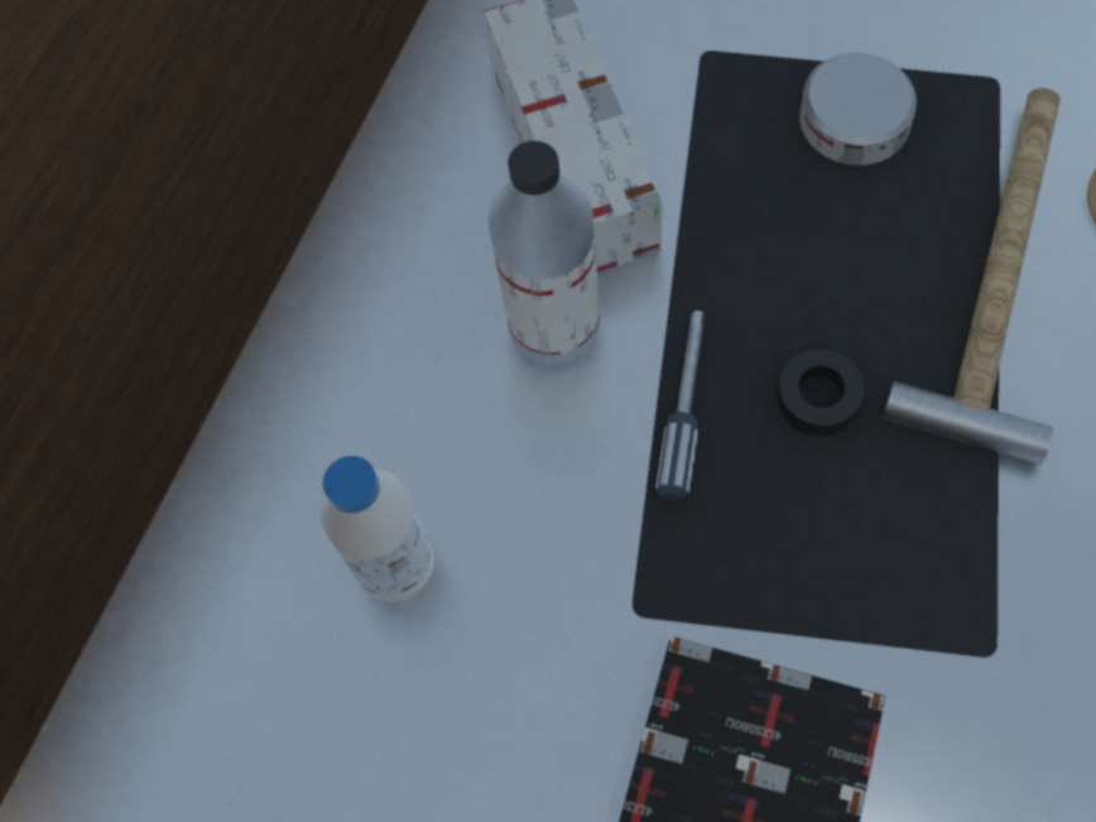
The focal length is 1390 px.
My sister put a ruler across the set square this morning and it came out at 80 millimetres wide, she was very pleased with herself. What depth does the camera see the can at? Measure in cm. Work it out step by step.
Real size ≈ 8.3 cm
Edge pixels: (802, 100), (911, 118)
Size in pixels = √((911 - 802)² + (118 - 100)²) = 110 px
Distance = focal length · real size / size in pixels = 1390 · 8.3 / 110 = 104.9 cm
